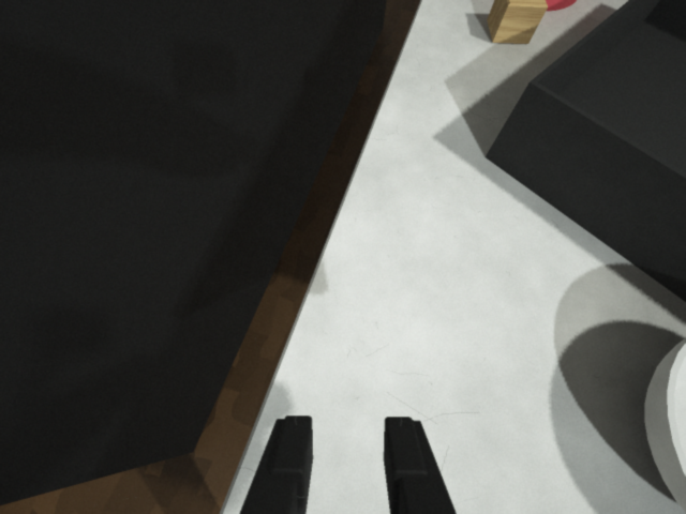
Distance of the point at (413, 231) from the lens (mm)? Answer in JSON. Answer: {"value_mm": 229}
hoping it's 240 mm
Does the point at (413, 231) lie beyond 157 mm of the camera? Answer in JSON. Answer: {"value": true}
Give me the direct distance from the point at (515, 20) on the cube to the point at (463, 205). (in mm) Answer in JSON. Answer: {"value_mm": 190}
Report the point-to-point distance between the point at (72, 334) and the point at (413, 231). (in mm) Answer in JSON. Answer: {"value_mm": 394}
